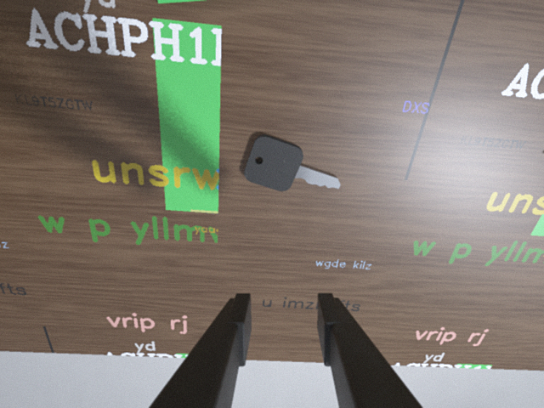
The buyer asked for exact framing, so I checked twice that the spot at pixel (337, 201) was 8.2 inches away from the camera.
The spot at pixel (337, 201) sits 8.2 inches from the camera.
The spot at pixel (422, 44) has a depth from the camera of 6.5 inches.
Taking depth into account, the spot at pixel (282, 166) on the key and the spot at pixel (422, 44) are 3.6 inches apart.
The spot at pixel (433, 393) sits 71.7 inches from the camera.
